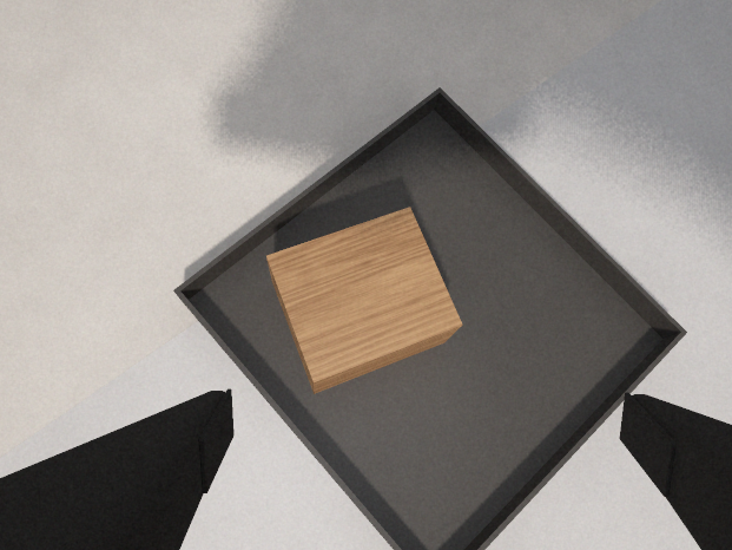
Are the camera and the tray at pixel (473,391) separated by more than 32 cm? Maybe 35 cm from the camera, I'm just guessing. no
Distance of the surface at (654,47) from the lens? ~33.3 cm
